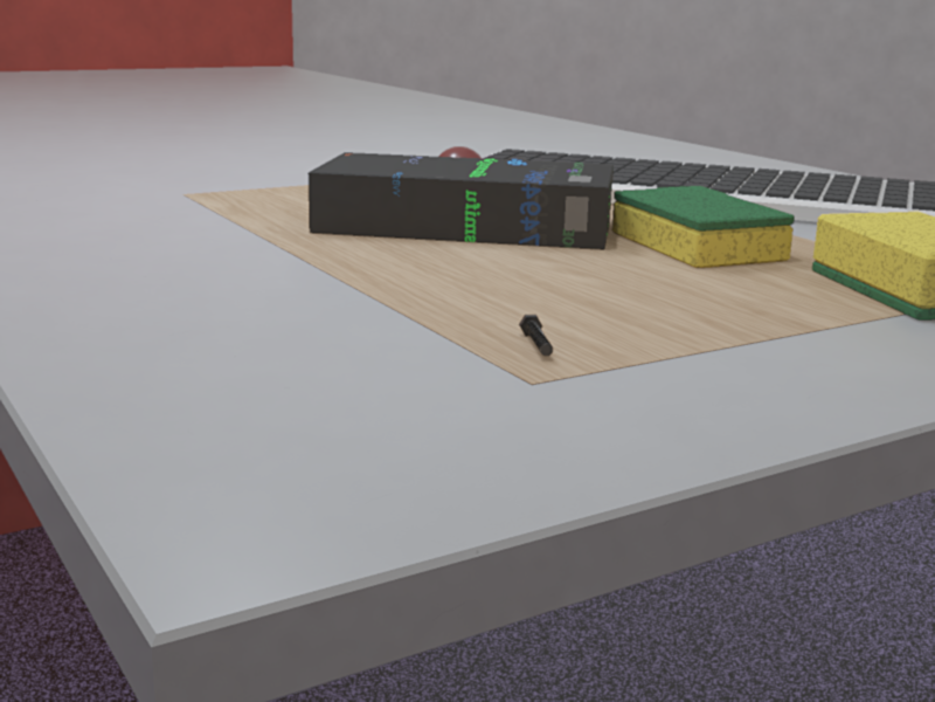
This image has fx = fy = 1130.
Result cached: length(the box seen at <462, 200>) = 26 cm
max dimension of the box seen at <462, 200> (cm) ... 26
